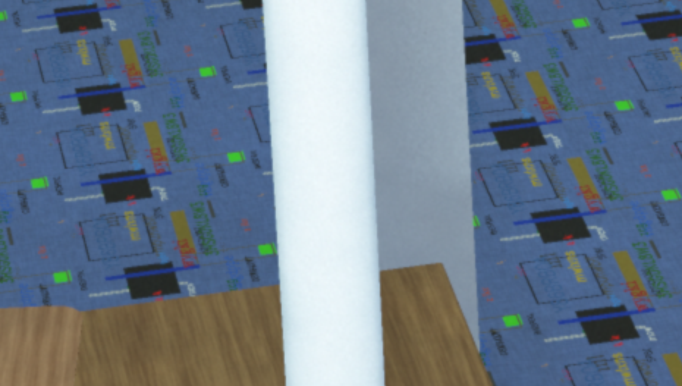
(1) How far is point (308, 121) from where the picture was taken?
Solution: 1.66 meters
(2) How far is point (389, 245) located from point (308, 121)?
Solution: 1.93 meters
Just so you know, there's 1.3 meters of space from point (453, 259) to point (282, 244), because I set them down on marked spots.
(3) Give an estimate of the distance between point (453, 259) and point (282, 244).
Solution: 1.3 meters
